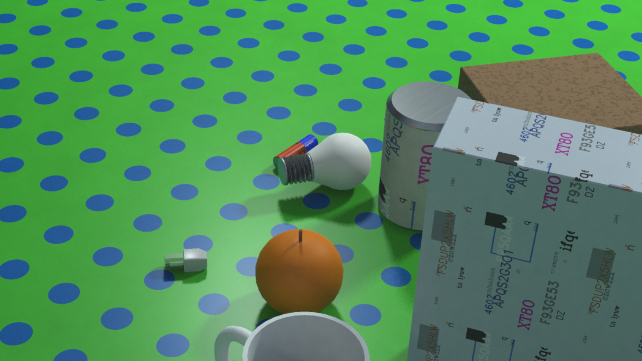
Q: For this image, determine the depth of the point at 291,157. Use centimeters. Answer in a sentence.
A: The range from the camera to the point at 291,157 is 89.2 centimetres.
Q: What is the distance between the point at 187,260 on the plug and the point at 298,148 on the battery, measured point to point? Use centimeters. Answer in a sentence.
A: The Euclidean distance from the point at 187,260 on the plug to the point at 298,148 on the battery measures 18.4 centimetres.
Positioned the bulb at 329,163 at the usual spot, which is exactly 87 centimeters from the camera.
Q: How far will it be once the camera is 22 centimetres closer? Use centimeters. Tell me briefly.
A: That would be 65 centimetres.
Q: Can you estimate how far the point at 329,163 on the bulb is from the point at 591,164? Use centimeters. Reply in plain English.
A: Straight-line distance, the point at 329,163 on the bulb to the point at 591,164: 32.1 centimetres.
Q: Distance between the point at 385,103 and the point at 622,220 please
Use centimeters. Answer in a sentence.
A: Between the point at 385,103 and the point at 622,220, the distance is 46.7 centimetres.
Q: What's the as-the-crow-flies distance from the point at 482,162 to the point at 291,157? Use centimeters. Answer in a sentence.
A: A straight line from the point at 482,162 to the point at 291,157 would be 30.9 centimetres long.
